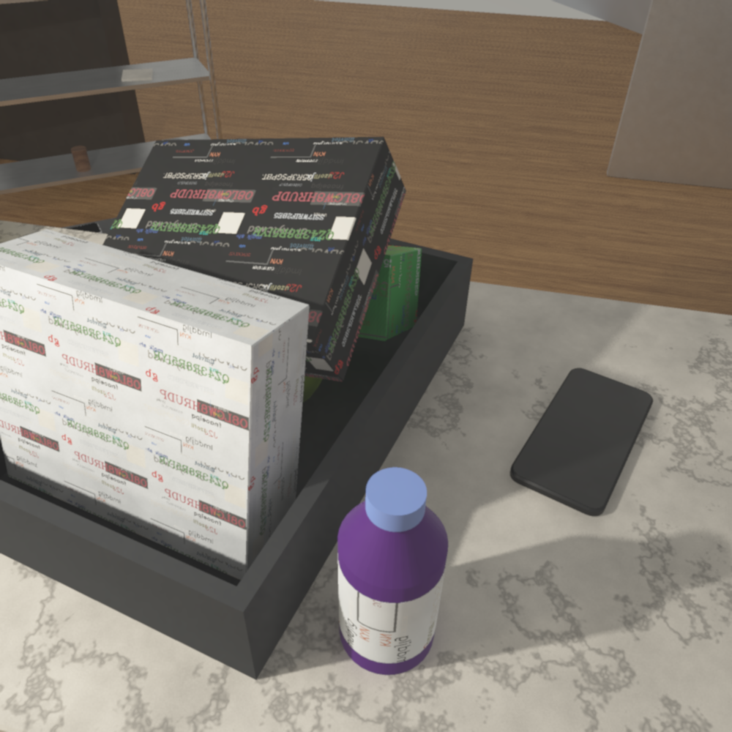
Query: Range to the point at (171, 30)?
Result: Approximately 389.1 cm.
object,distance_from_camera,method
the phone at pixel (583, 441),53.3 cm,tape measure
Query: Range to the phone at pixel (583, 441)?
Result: You said it's 53.3 cm.
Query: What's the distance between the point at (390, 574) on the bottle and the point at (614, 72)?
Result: It comes to 369.5 cm.
